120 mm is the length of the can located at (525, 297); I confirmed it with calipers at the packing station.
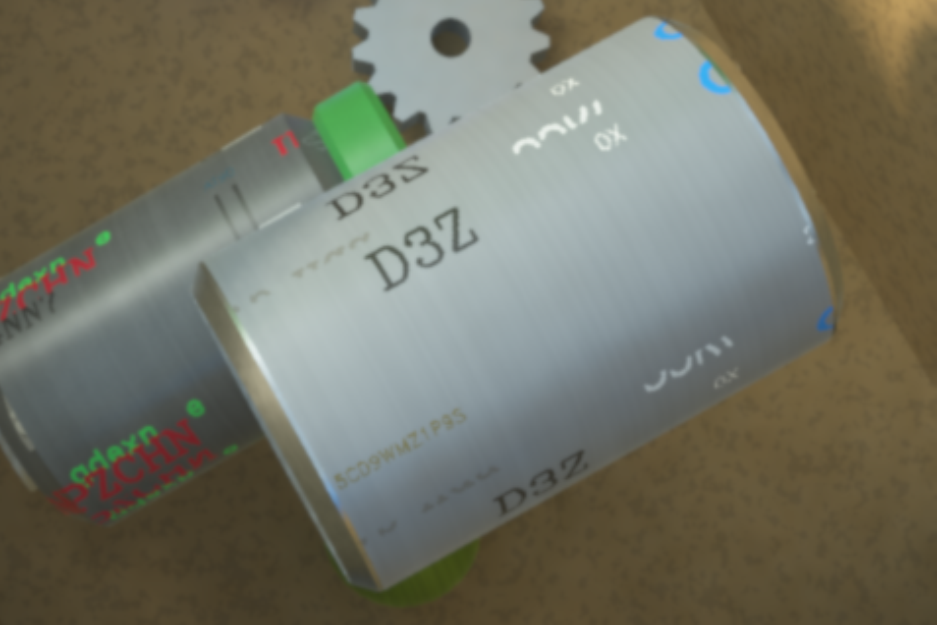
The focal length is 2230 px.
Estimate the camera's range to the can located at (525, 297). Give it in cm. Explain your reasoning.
Actual size ≈ 12.0 cm (from the question)
Endpoints: (269, 437), (793, 149)
Size in pixels = √((793 - 269)² + (437 - 149)²) = 598 px
Distance = focal length × actual size / size in pixels = 2230 × 12.0 / 598 = 44.7 cm
